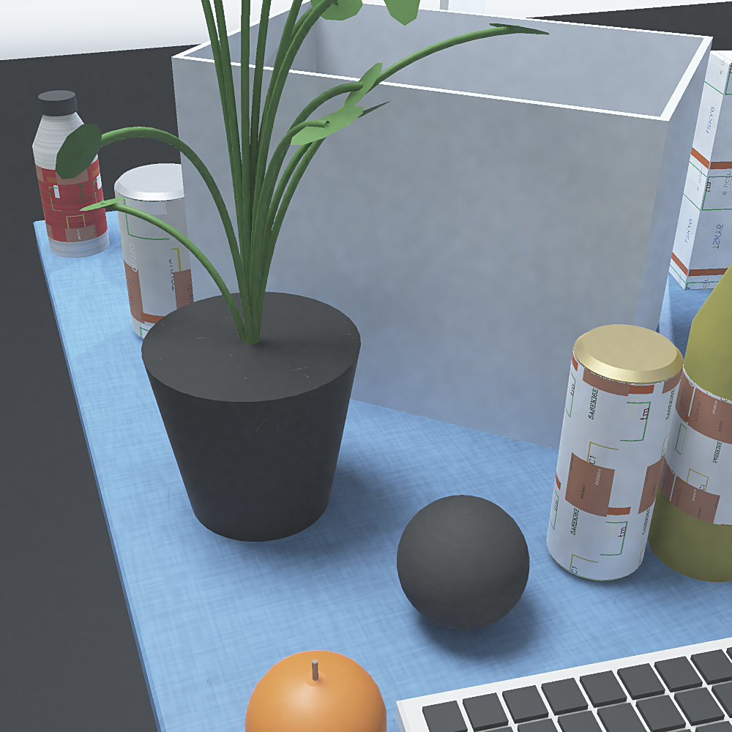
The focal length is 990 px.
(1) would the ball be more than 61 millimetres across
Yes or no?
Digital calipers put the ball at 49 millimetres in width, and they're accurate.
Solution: no
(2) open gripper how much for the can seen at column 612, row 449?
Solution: 39 millimetres
